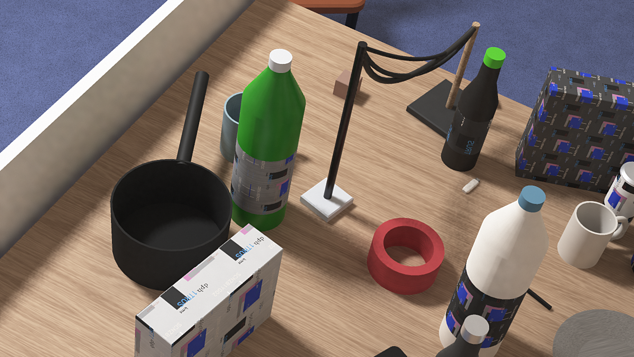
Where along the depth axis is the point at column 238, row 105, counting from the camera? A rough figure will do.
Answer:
5ft.
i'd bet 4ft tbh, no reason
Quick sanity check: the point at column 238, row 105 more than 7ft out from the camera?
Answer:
No.
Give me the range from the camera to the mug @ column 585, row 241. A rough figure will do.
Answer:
5ft.
